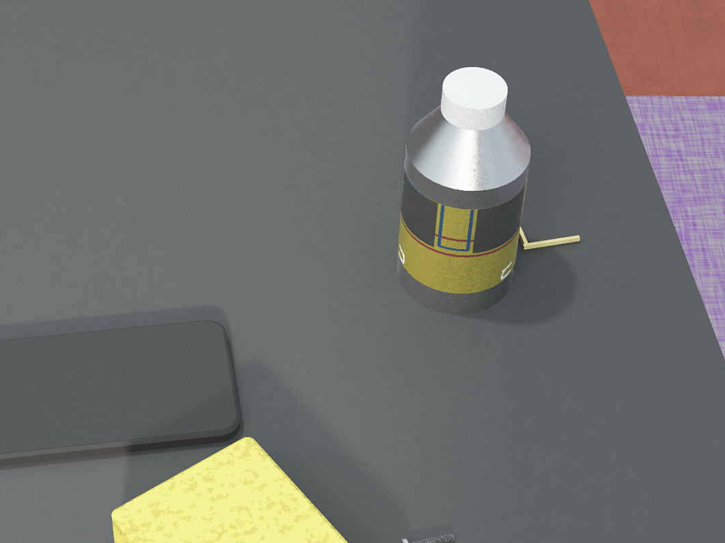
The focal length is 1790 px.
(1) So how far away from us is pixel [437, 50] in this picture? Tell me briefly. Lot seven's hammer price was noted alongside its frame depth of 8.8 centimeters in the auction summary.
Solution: The distance between the lens and pixel [437, 50] is 104 centimeters.
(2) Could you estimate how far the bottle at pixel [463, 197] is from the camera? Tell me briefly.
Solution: The z-distance from the camera to the bottle at pixel [463, 197] is 83.8 centimeters.
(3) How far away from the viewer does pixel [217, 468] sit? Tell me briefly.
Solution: The camera is separated from pixel [217, 468] by 77.5 centimeters.
